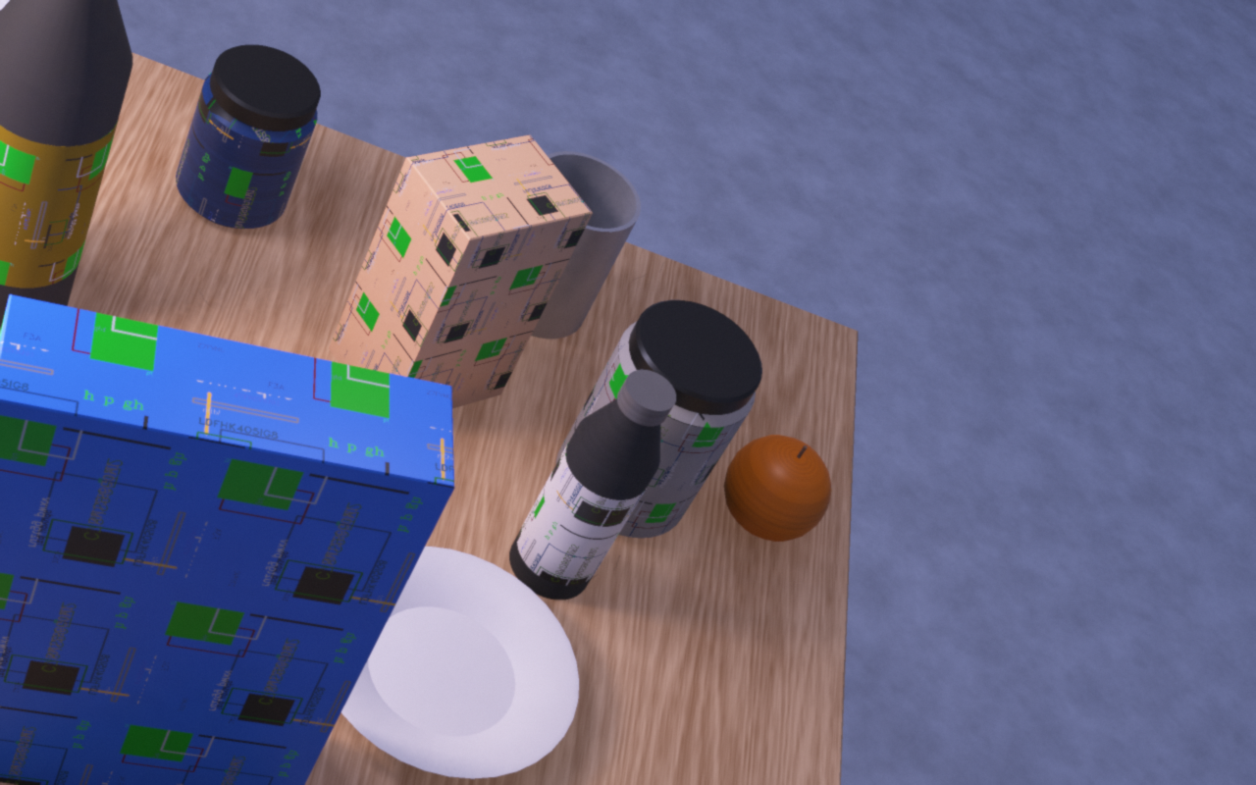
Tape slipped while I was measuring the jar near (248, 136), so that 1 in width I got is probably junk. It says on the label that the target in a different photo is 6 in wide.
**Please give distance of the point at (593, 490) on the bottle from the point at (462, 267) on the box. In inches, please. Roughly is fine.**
6

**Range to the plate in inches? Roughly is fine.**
44

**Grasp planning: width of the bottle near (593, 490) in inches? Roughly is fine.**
2

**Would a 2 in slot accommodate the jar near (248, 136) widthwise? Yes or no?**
no

